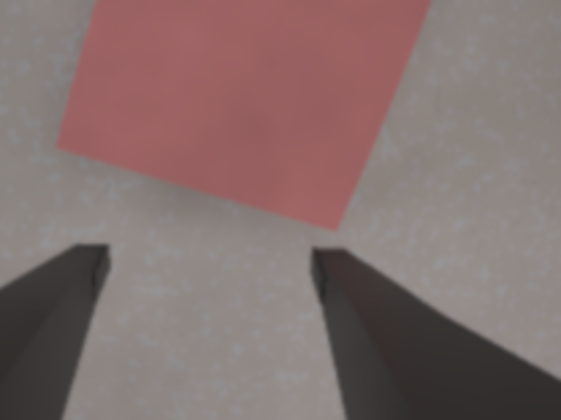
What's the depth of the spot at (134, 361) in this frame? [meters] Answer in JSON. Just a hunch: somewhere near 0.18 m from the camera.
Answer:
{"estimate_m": 0.173}
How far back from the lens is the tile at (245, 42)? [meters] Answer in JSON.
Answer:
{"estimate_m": 0.137}
